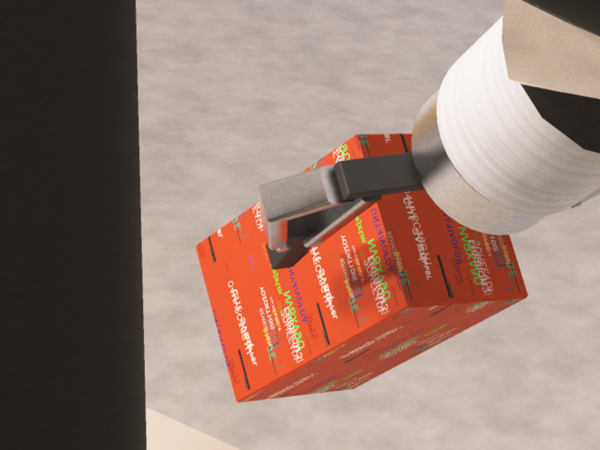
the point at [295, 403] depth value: 210.7 cm.
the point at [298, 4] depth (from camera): 321.3 cm.
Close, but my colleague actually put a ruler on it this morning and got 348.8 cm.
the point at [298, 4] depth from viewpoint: 348.8 cm.
